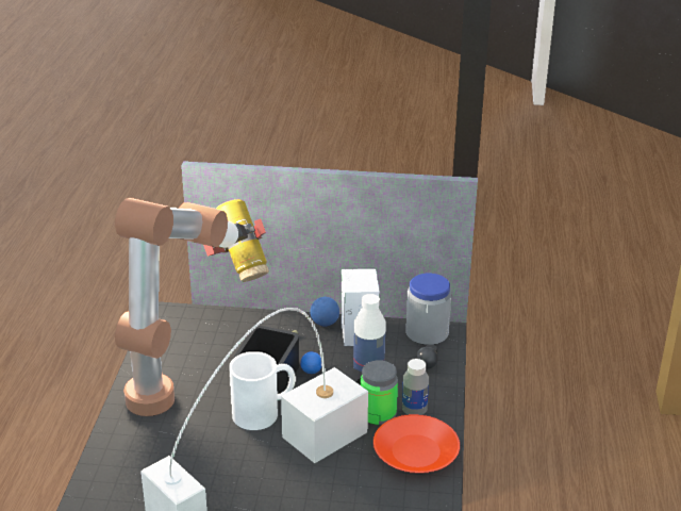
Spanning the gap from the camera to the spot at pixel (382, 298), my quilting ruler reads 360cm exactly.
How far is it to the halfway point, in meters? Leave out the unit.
1.8

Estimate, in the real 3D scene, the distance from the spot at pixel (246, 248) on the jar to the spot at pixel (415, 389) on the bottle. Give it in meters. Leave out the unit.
0.64

